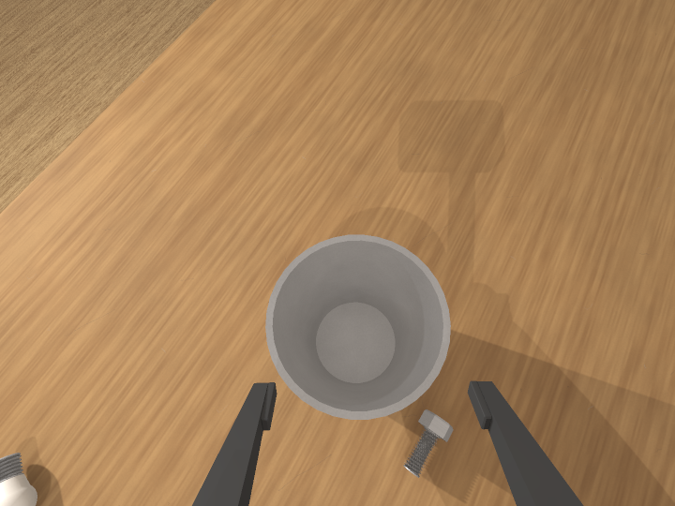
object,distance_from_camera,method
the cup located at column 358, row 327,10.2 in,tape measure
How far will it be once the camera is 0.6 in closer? It works out to 9.6 in.
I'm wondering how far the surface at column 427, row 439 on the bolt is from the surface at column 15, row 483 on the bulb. Straight line: 10.2 in.
